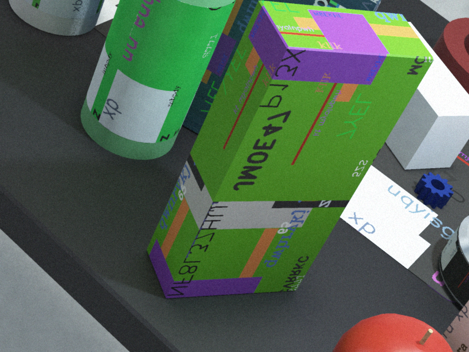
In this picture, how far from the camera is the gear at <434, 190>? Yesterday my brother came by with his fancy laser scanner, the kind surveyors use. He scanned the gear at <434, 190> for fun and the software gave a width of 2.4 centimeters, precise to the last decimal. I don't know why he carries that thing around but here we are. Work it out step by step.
True size = 2.4 cm (as stated)
Endpoints: (419, 181), (448, 200)
Apparent size = sqrt((448 - 419)**2 + (200 - 181)**2) = 35 px
Focal length ~ 1070 px
Distance from the camera = focal length * true size / apparent size = 1070 * 2.4 / 35 = 73.4 cm
